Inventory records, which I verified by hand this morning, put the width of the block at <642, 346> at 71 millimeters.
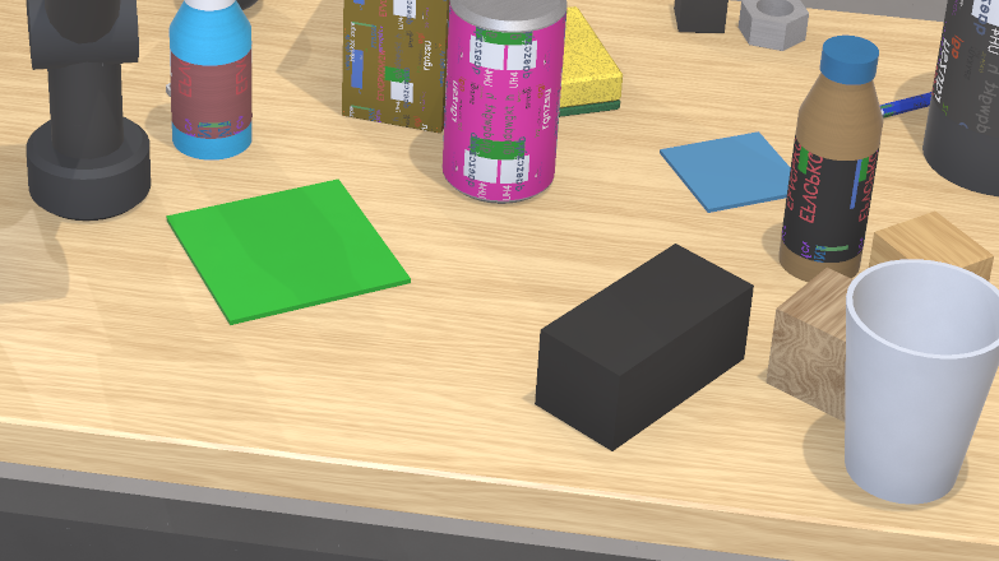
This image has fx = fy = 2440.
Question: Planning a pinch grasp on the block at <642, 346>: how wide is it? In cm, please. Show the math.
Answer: True size ≈ 7.1 cm, as given
There's nothing to calculate: the width is 7.1 cm.
